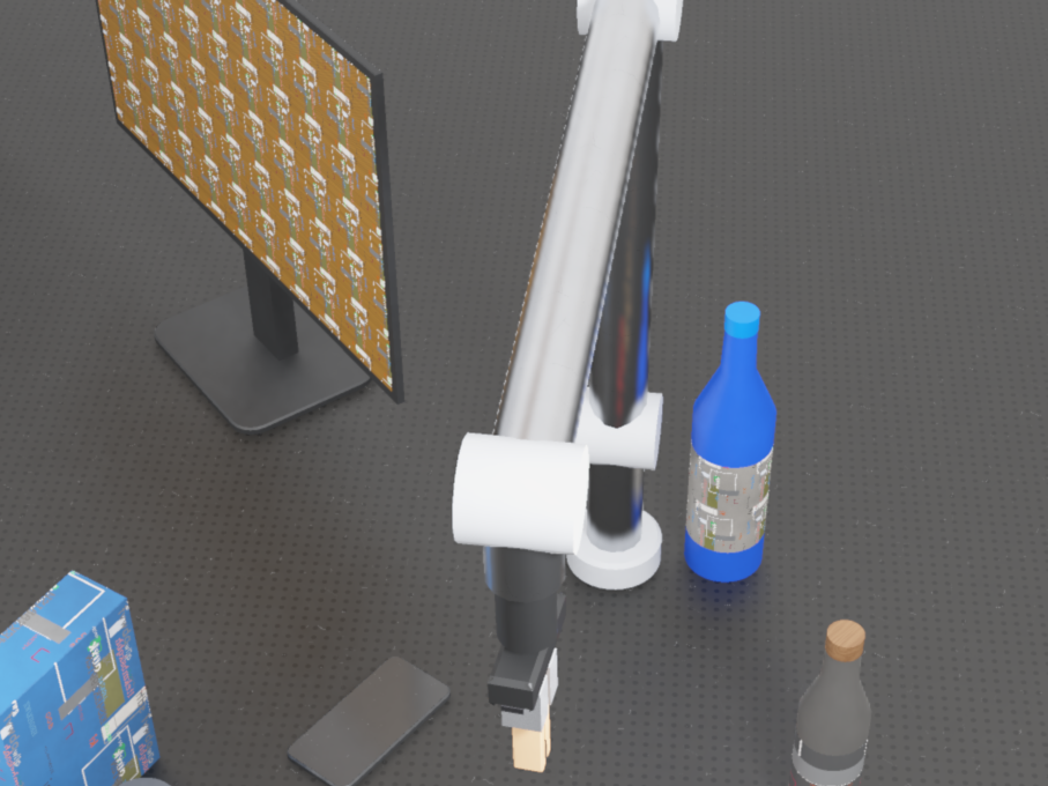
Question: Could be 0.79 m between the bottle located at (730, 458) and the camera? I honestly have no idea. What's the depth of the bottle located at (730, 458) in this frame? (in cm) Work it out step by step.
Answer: True size ~ 7.5 cm
Edges: (690, 437), (772, 445)
Size in pixels = sqrt((772 - 690)**2 + (445 - 437)**2) = 82 px
Focal length ~ 2120 px
Distance = focal length * true size / size in pixels = 2120 * 7.5 / 82 = 193.9 cm
